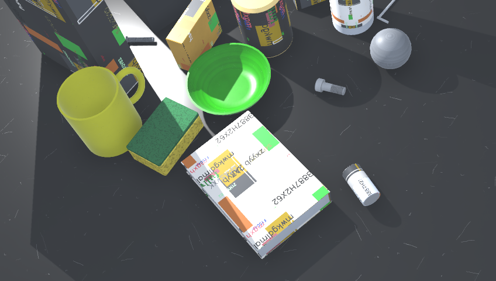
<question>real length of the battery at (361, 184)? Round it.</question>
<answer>~6 centimeters.</answer>
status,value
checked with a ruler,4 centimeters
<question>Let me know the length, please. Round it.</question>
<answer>4 centimeters.</answer>
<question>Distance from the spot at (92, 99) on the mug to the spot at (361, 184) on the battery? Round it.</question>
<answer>~30 centimeters.</answer>
